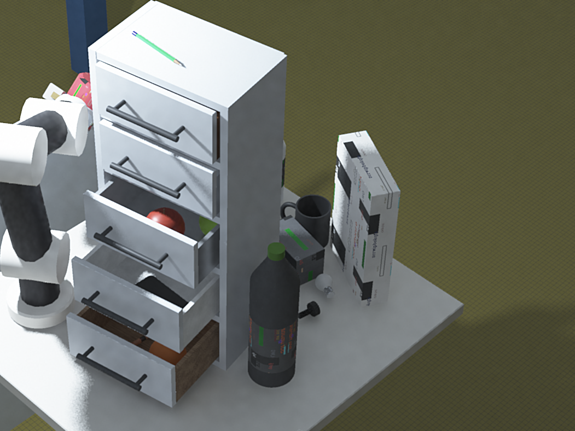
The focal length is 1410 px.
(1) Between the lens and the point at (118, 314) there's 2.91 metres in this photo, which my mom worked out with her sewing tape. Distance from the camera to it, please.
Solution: 2.91 metres
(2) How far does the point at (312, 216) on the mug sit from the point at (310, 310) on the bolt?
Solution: 0.3 metres
